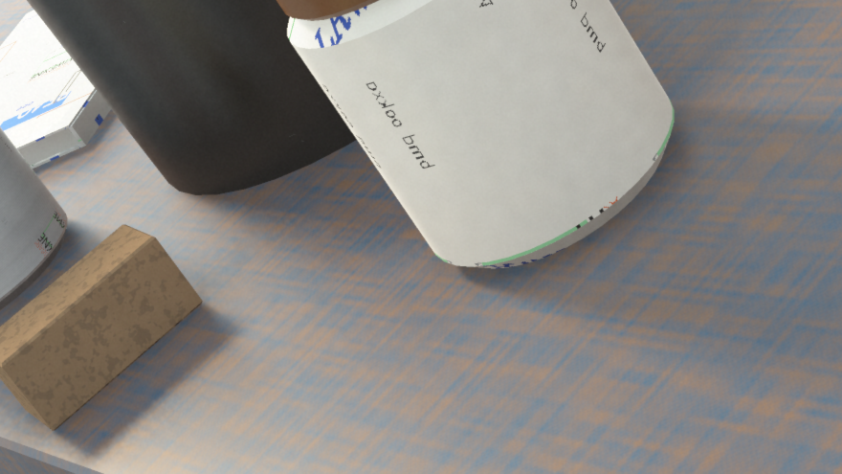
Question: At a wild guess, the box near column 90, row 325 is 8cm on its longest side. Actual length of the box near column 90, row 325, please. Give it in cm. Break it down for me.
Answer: Distance from the camera ≈ 62.5 cm
Endpoints: (11, 391), (170, 258)
Apparent size = √((170 - 11)² + (391 - 258)²) = 207 px
Focal length ≈ 2060 px
Real size = distance from the camera · apparent size / focal length = 62.5 · 207 / 2060 = 6.3 cm
